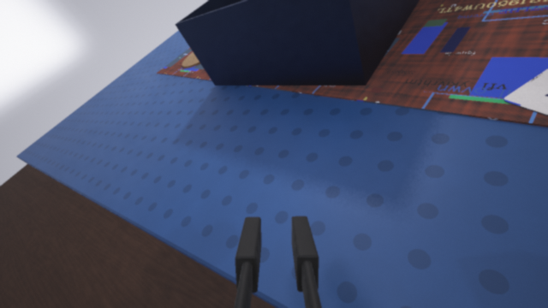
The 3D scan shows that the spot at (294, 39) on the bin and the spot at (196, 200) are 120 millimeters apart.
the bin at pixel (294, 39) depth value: 162 millimeters.
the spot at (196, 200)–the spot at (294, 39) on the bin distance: 120 millimeters.
